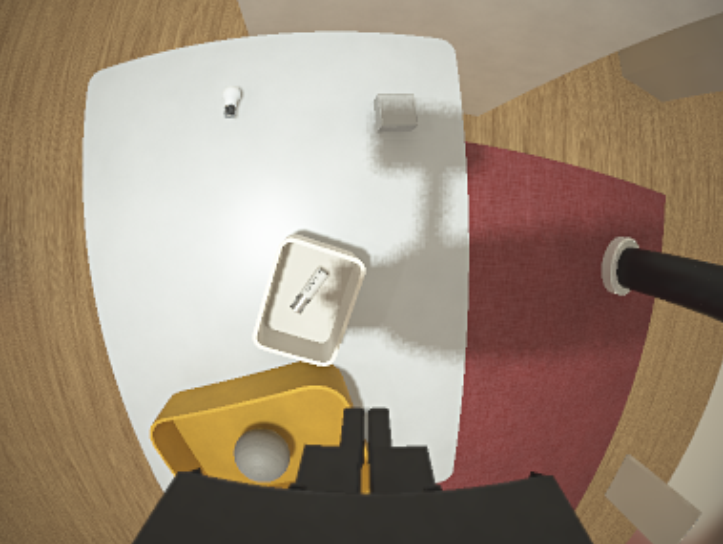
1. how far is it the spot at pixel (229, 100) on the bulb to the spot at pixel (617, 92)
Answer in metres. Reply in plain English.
Somewhere around 1.983 meters.
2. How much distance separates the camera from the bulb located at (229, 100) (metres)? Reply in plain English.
0.277 meters from the camera.
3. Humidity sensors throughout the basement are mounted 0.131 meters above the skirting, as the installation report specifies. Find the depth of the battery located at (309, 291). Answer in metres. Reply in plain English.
Approximately 0.324 meters.
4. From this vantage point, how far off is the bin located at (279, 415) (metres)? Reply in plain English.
Around 0.36 meters.
